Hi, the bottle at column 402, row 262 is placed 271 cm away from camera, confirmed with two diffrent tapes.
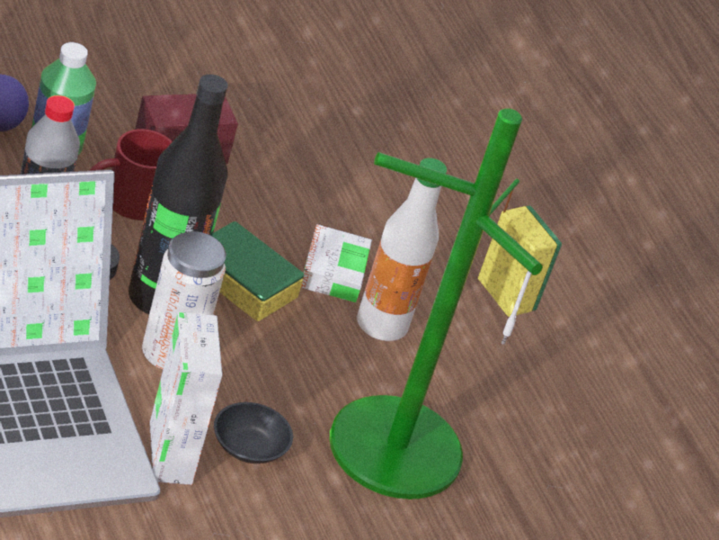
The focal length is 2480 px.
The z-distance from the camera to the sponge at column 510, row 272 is 257 cm.
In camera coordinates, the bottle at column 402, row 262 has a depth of 271 cm.
